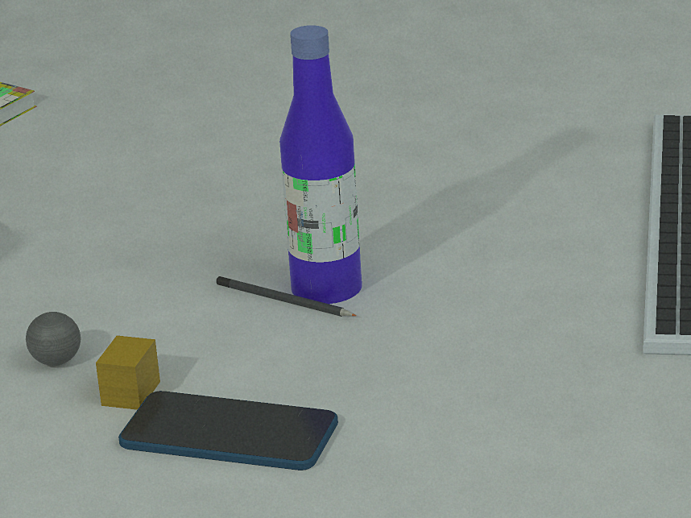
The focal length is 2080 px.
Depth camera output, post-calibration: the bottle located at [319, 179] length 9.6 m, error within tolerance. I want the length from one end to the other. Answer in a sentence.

I think there's been a mix-up: it looks like 0.24 m, not 9.6 m.

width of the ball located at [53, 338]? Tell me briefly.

Just about 0.04 m.

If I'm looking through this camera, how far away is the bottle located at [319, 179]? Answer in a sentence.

That's 1.68 m.

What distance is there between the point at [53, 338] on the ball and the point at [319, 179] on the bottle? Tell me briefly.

Looks like 0.25 m.

